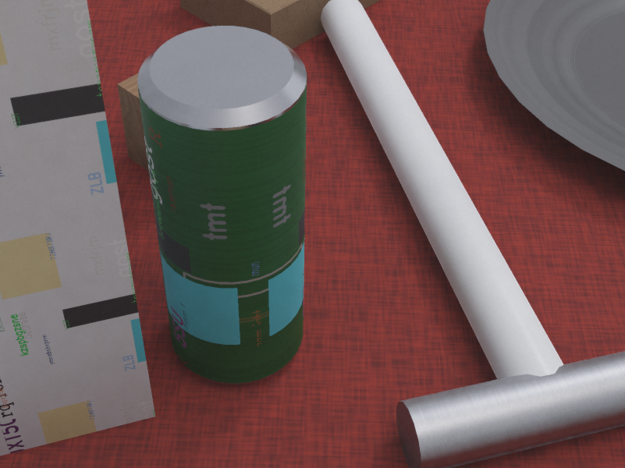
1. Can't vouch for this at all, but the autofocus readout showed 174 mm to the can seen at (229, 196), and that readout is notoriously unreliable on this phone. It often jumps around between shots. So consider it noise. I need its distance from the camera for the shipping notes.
306 mm
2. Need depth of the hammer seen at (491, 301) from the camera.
381 mm
